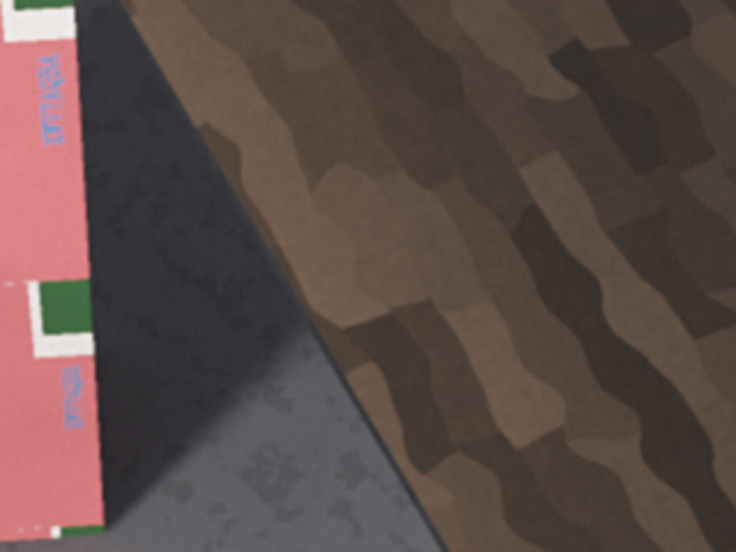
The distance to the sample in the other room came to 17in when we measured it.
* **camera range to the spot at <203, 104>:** 57in.
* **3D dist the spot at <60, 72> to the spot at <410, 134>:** 43in.
